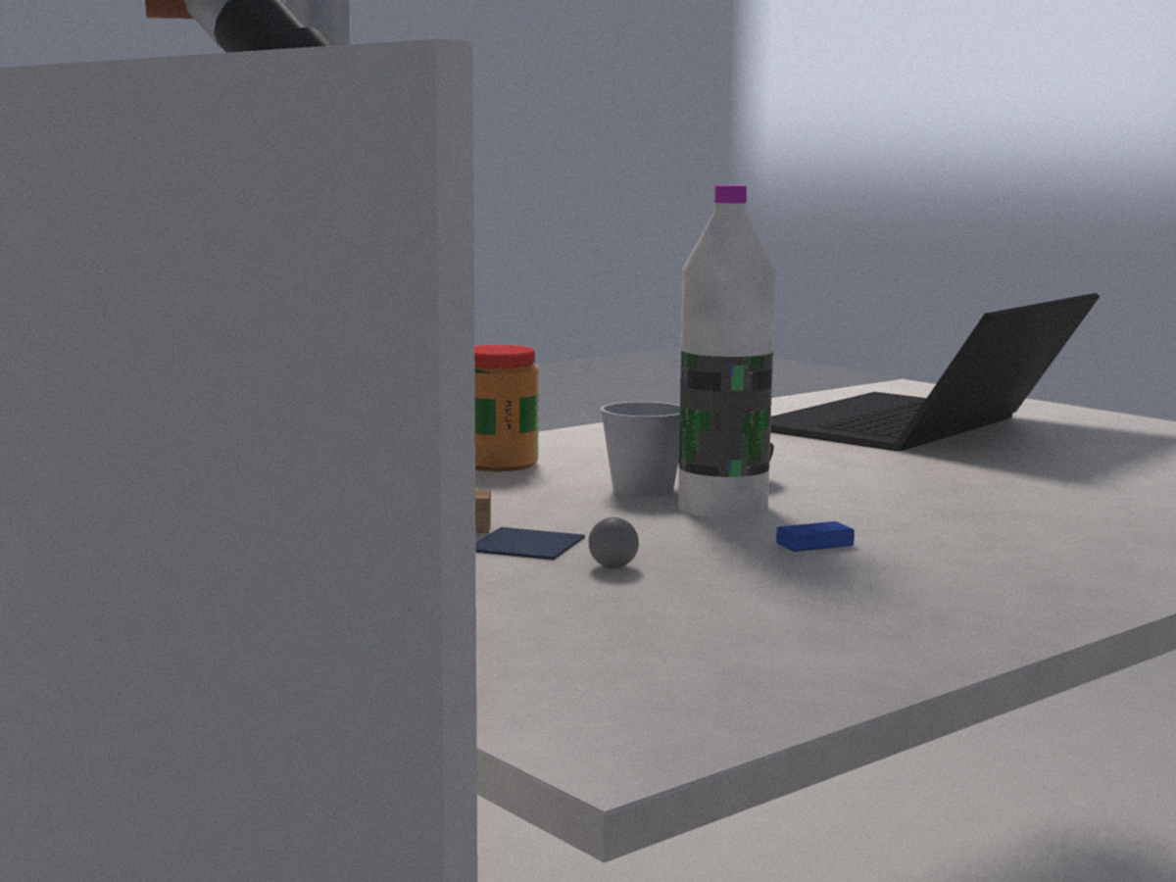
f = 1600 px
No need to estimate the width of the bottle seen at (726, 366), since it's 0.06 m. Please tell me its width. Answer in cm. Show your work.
Physical size ≈ 6.0 cm (as stated)
So the width is 6.0 cm.
